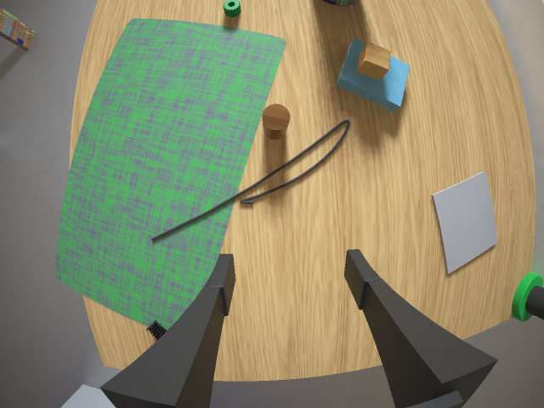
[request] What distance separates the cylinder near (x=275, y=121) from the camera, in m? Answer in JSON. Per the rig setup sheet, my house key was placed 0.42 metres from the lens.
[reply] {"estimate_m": 0.233}
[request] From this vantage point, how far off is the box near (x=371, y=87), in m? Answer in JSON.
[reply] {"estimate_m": 0.254}
